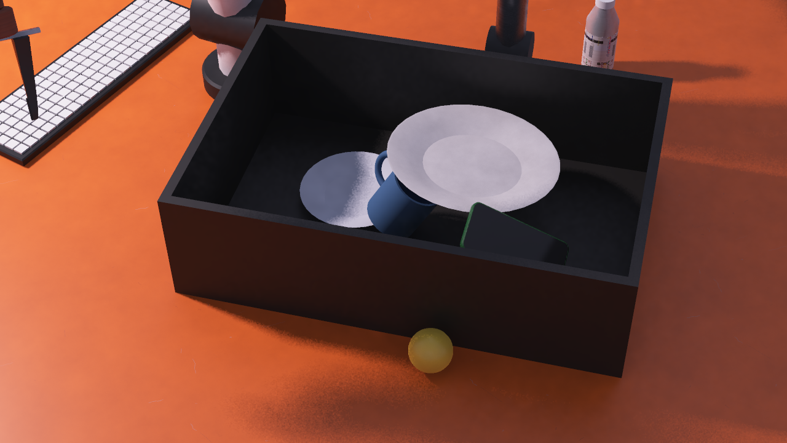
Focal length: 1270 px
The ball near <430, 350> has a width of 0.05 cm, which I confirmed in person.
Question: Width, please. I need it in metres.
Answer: I think there's been a mix-up: it looks like 0.05 m, not 0.05 cm.

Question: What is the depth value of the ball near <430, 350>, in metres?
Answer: approx. 1.57 m

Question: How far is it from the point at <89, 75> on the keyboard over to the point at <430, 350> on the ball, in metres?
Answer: approx. 0.8 m

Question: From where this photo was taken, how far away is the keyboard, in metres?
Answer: approx. 2.02 m

